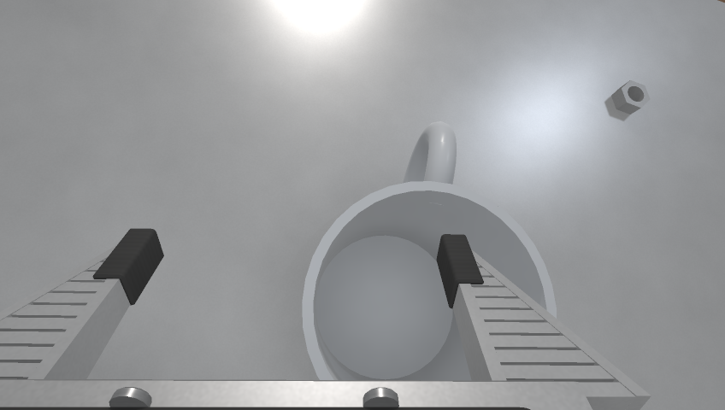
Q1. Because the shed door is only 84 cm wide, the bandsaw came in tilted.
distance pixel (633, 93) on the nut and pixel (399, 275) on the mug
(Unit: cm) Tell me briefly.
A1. Somewhere around 18.4 cm.

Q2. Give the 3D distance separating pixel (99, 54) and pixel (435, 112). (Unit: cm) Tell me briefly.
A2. 18.4 cm or so.

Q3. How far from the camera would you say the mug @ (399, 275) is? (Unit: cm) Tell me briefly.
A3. Depth: 18.8 cm.

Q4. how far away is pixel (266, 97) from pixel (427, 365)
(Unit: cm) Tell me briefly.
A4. roughly 15.9 cm

